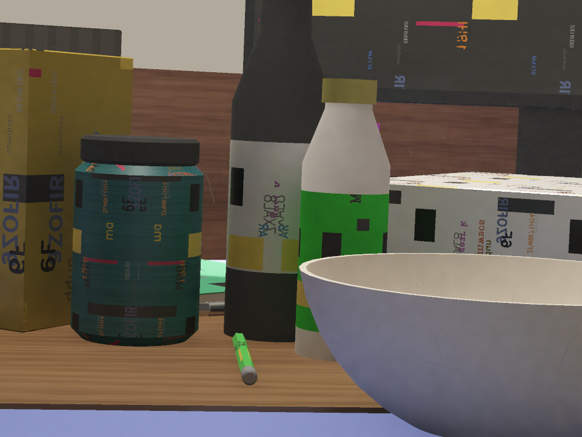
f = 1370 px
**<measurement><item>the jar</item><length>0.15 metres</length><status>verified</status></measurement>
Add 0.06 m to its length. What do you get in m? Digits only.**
0.21

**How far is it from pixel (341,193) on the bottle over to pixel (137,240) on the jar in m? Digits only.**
0.149

